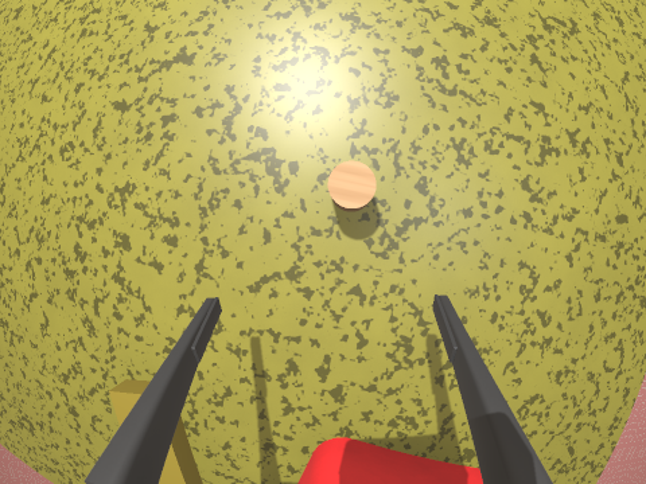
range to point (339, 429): 22 cm
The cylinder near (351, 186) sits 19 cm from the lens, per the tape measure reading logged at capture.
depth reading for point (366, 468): 19 cm
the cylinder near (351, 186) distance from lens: 19 cm
